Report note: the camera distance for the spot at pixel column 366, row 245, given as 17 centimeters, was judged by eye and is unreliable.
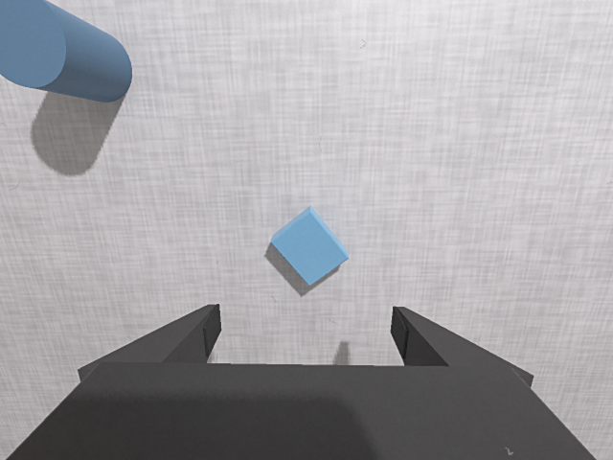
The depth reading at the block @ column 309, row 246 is 18 centimeters.
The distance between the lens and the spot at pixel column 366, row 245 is 20 centimeters.
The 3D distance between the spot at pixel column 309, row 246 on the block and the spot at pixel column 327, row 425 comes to 12 centimeters.
